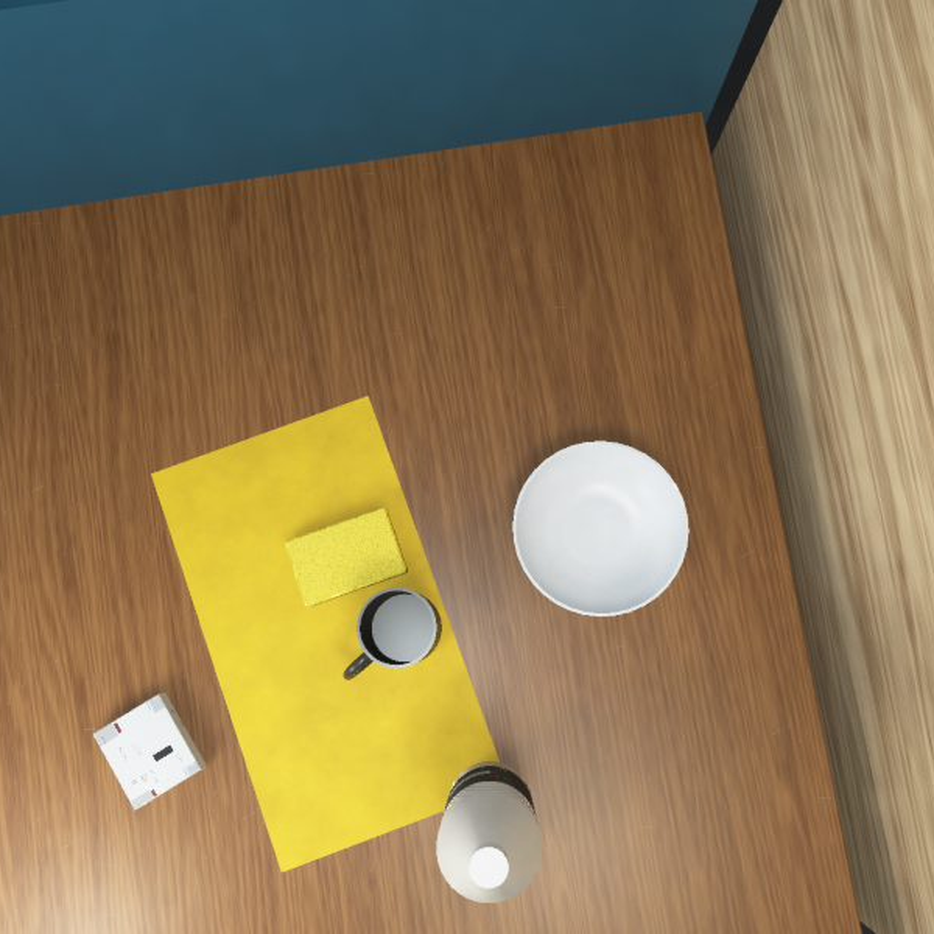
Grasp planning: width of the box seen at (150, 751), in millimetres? 83 millimeters
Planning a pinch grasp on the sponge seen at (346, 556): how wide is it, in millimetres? 70 millimeters
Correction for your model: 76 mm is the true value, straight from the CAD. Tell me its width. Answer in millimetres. 76 millimeters
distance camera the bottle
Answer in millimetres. 959 millimeters
